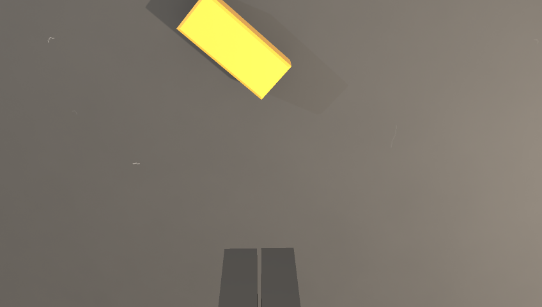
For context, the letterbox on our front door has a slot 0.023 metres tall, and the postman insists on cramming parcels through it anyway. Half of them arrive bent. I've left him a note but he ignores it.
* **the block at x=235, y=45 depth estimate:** 0.265 metres
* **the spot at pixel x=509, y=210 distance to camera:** 0.333 metres
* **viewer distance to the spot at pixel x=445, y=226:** 0.338 metres
